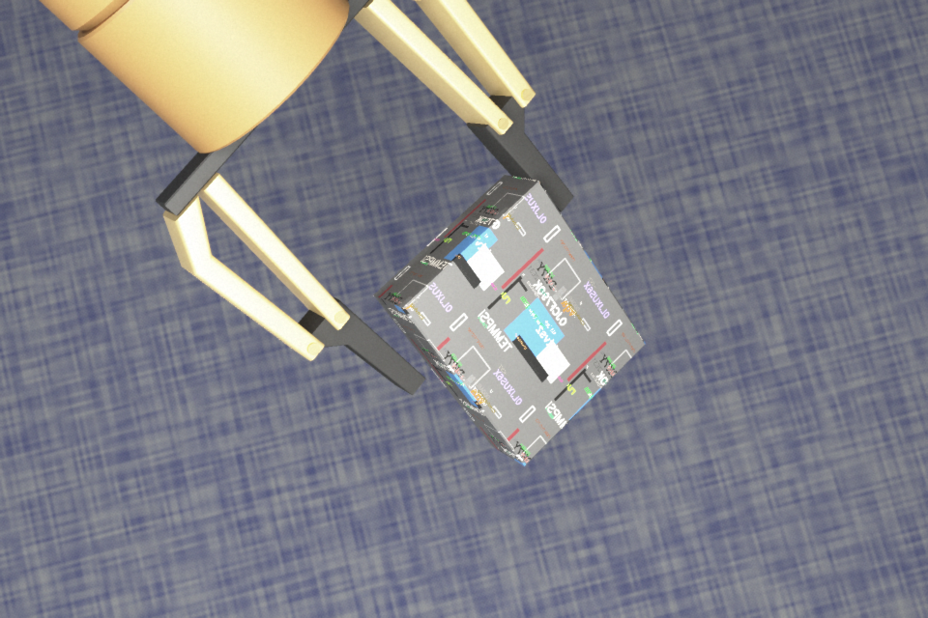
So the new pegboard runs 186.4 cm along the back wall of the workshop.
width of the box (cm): 7.8
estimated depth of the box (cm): 43.8
